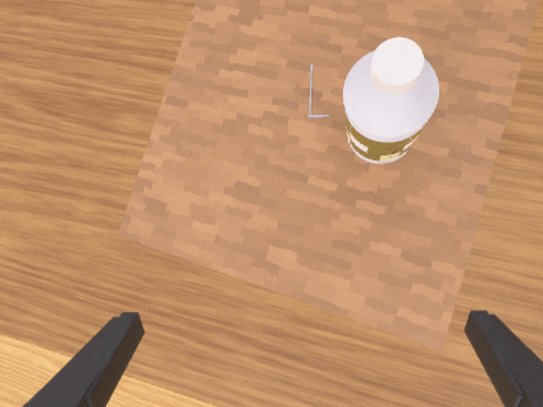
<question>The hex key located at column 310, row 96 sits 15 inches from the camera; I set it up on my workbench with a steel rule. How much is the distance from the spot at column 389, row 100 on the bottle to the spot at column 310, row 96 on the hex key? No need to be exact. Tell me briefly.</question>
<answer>7 inches</answer>
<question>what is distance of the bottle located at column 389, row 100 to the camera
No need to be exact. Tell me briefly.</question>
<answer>9 inches.</answer>
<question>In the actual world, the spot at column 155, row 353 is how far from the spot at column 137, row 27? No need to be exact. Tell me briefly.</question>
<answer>Straight line: 17 inches.</answer>
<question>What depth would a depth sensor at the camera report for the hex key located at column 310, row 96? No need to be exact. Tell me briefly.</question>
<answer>No need to estimate: it's 15 inches.</answer>
